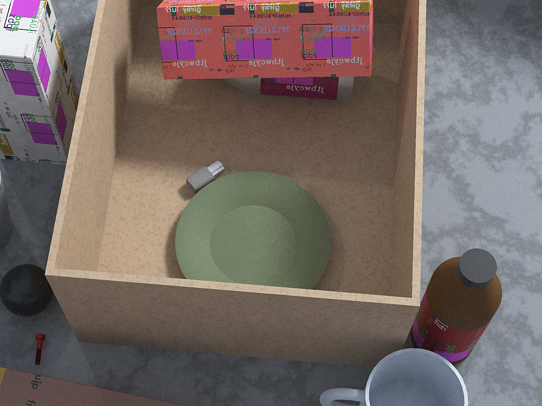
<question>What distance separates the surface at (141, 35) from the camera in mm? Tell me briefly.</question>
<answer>Maybe 1117mm.</answer>
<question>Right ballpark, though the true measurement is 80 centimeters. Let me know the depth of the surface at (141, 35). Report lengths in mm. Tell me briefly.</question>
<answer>800mm, going by the figure you gave.</answer>
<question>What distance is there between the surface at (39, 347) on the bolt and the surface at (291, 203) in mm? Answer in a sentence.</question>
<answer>It comes to 201mm.</answer>
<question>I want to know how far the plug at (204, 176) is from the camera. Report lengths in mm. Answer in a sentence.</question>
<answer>It's 734mm away.</answer>
